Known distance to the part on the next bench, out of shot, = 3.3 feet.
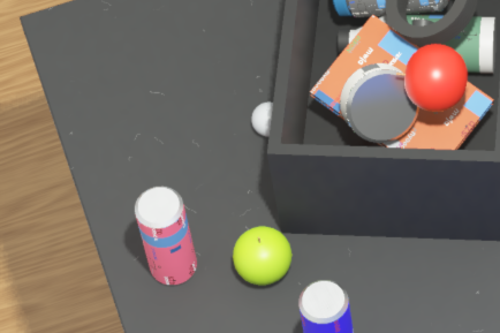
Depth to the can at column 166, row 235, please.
10.2 feet from the camera.
